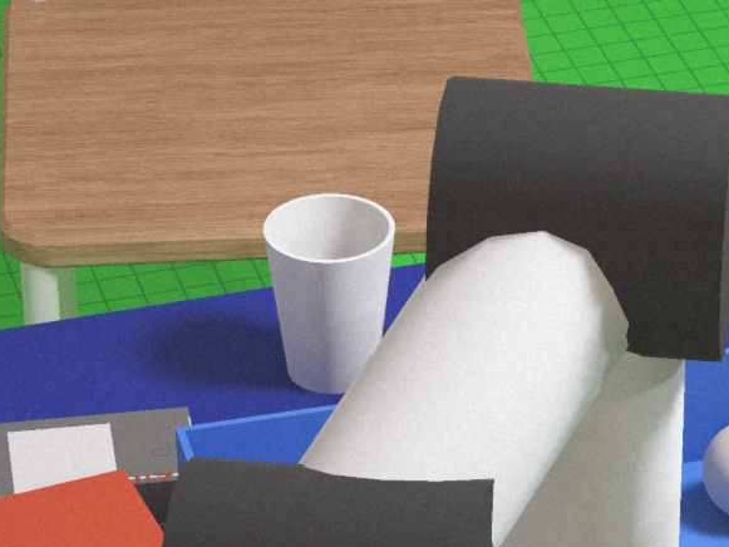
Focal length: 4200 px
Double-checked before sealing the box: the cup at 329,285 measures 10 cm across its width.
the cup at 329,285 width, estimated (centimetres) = 10
